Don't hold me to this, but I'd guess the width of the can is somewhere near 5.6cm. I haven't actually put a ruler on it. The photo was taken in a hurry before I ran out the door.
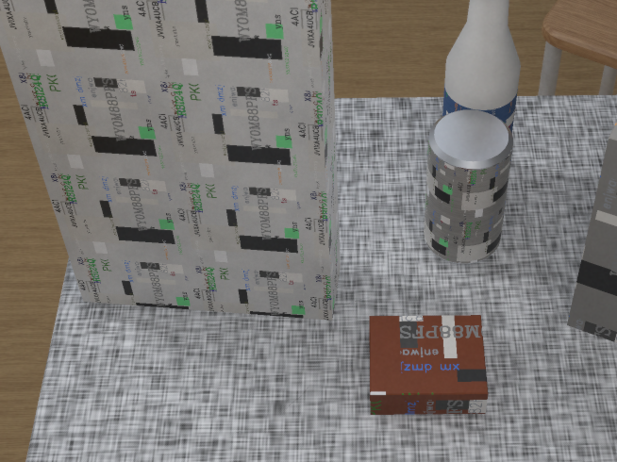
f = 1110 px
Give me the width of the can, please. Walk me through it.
Depth ≈ 87.9 cm
Opposite edges: (427, 184), (507, 189)
Size in the image = sqrt((507 - 427)^2 + (189 - 184)^2) = 80 px
Real size = depth * size in the image / focal length = 87.9 * 80 / 1110 = 6.3 cm
